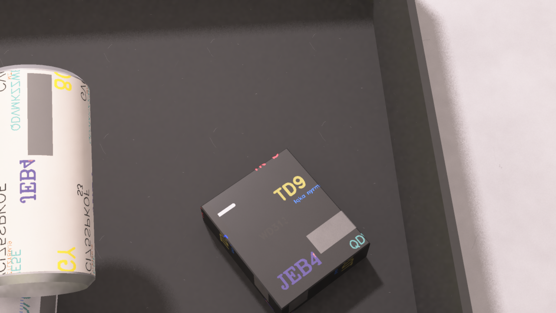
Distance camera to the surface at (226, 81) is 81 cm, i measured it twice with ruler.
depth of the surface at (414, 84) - 65 cm
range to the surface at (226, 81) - 81 cm
